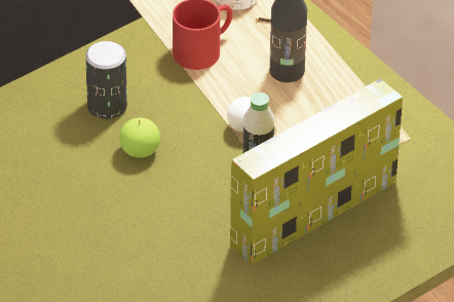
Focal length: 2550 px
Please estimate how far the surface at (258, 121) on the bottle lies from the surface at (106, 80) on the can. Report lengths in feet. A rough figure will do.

1

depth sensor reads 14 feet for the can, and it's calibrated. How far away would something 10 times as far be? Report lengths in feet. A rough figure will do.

140

